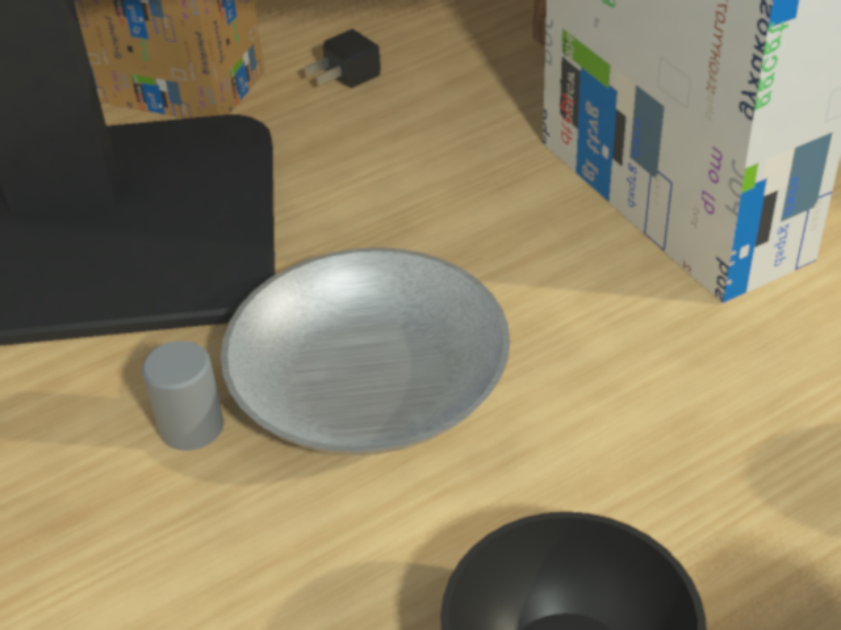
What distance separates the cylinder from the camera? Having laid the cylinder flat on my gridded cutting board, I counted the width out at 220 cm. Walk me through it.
220 cm can't be right, so I'll go by the picture.
Physical size ≈ 2.8 cm
Endpoints: (151, 403), (216, 387)
Size in pixels = sqrt((216 - 151)^2 + (403 - 387)^2) = 67 px
Focal length ≈ 1250 px
Distance = focal length * physical size / size in pixels = 1250 * 2.8 / 67 = 52.2 cm
